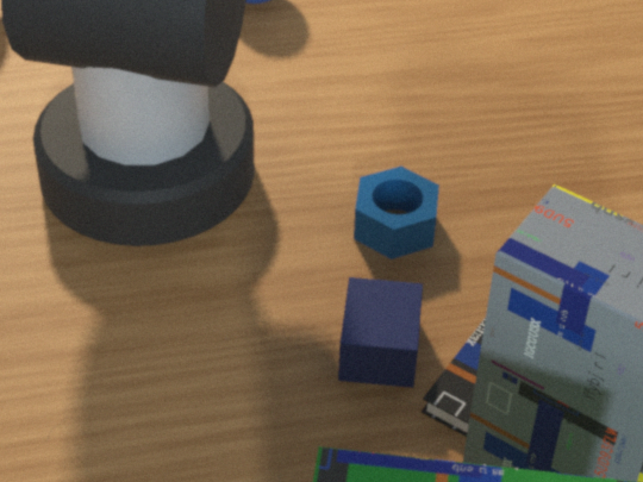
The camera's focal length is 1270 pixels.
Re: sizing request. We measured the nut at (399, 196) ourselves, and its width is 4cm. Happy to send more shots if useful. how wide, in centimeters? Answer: 4cm
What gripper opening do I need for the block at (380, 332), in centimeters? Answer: 3cm
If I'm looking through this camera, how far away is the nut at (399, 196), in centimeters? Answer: 65cm
